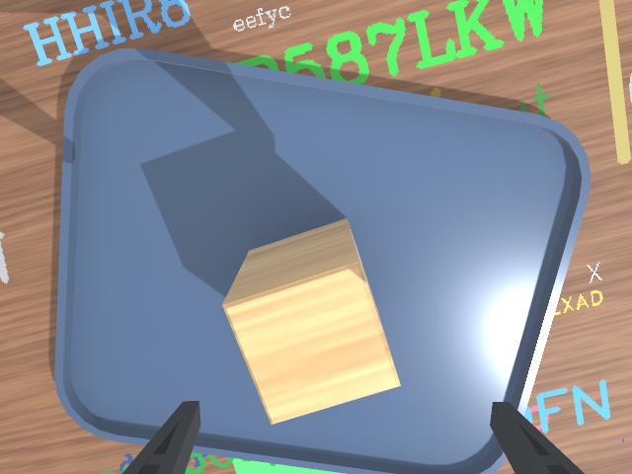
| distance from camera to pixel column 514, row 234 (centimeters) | 24.4 |
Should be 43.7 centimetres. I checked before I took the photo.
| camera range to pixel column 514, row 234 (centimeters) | 43.7 |
